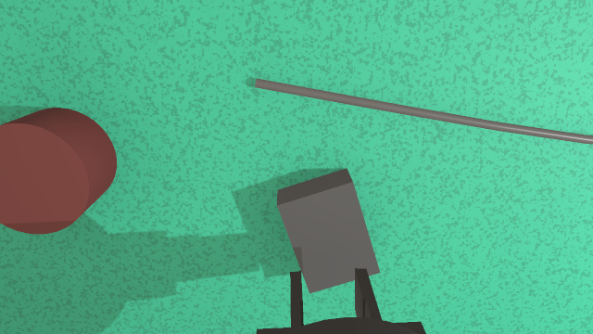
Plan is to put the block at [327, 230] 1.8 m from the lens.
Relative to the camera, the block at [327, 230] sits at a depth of 0.199 m.
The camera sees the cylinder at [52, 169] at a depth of 0.172 m.
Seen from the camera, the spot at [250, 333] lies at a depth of 0.239 m.
